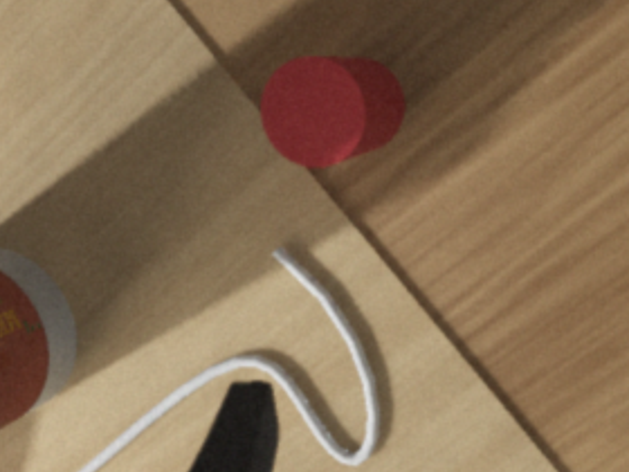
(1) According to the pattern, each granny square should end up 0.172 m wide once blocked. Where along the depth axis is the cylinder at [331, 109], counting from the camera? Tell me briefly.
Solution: 0.228 m.
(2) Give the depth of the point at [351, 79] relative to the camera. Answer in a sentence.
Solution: It's 0.224 m away.
